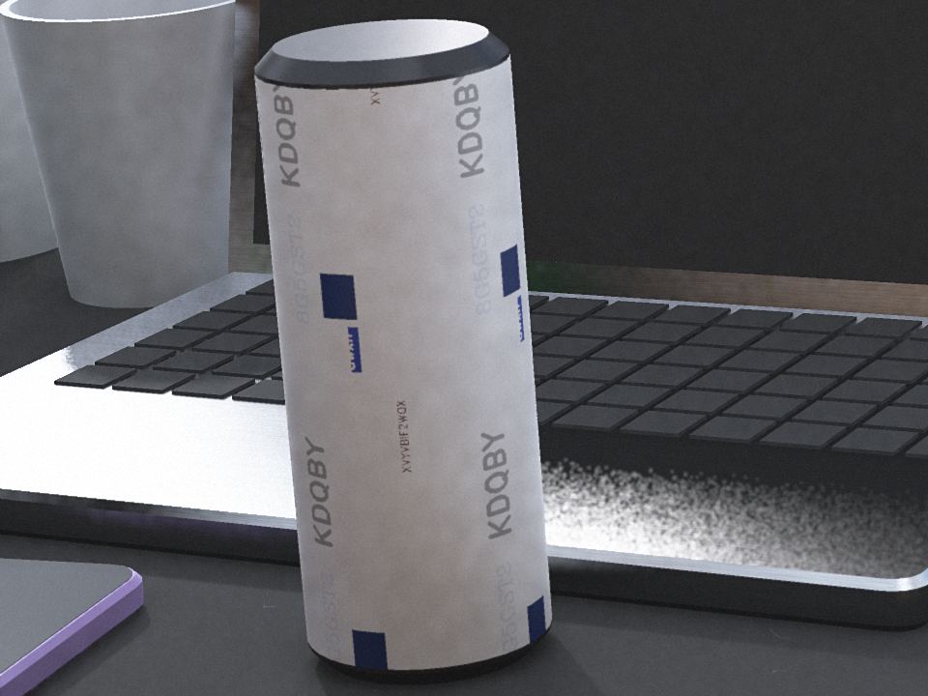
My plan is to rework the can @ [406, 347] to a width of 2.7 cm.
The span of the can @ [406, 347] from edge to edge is 5.2 cm.
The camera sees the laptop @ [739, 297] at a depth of 98.2 cm.
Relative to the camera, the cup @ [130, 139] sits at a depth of 105 cm.
